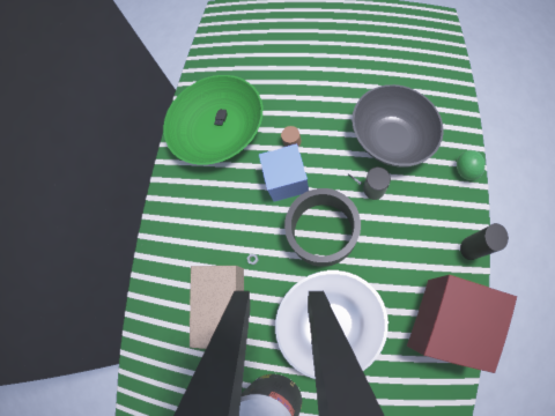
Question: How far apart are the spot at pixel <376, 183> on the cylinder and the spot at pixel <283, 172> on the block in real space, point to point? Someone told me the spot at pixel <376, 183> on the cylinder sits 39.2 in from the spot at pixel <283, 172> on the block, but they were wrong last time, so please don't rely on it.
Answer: 4.6 in

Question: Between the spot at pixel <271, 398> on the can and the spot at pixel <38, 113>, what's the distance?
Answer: 23.2 in

